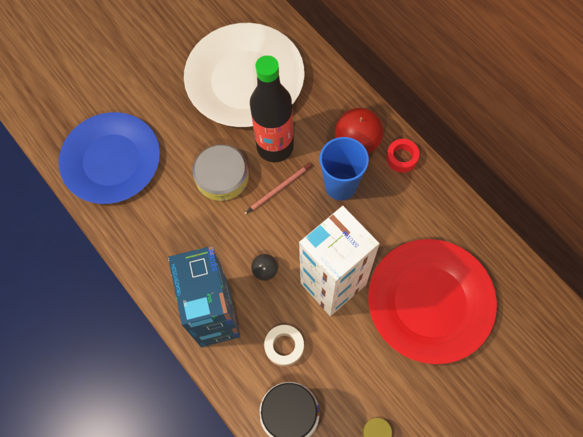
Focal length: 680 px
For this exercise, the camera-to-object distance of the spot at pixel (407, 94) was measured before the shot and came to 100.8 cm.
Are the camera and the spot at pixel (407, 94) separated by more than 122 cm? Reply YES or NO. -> NO
